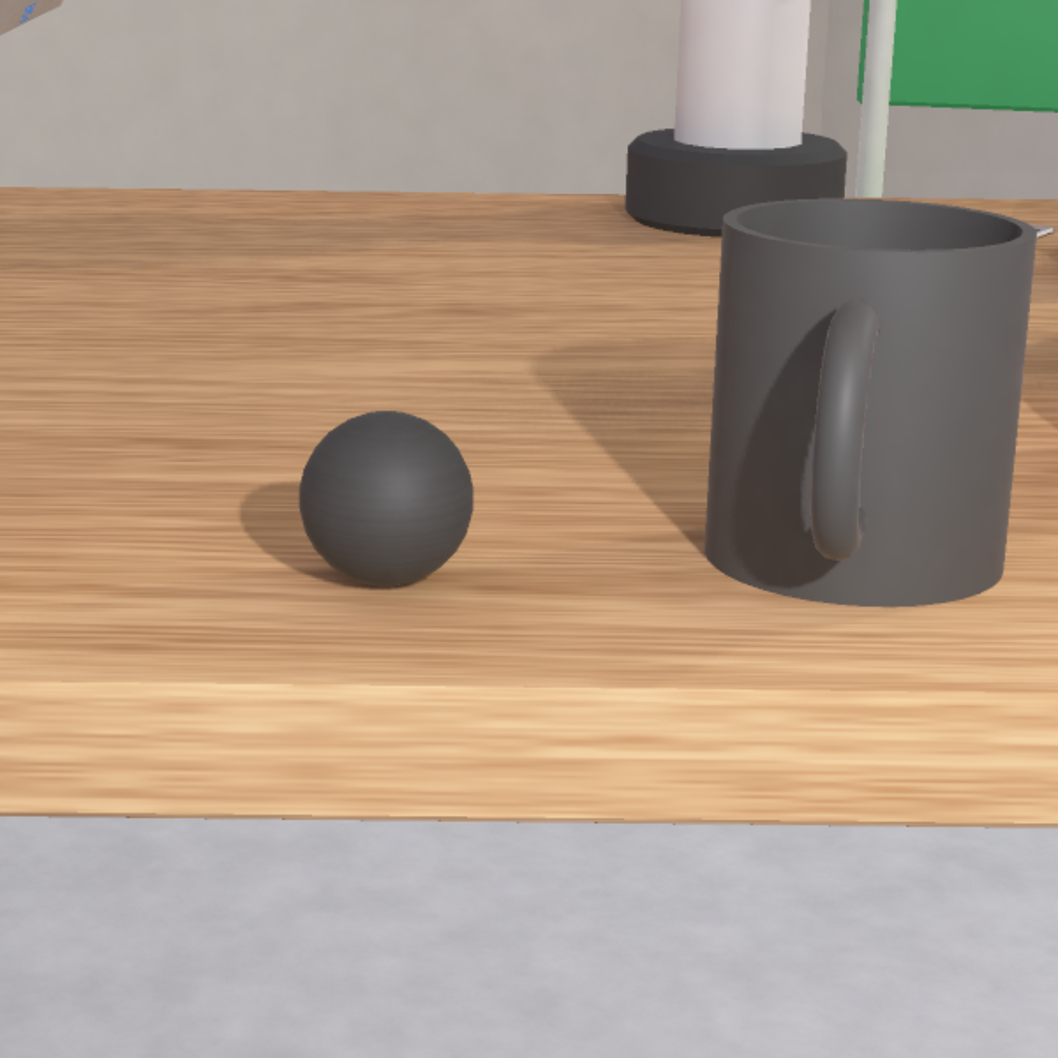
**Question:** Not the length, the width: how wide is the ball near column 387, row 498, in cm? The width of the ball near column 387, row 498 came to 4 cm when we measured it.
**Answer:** 4 cm

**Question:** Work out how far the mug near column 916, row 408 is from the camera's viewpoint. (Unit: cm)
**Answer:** 51 cm

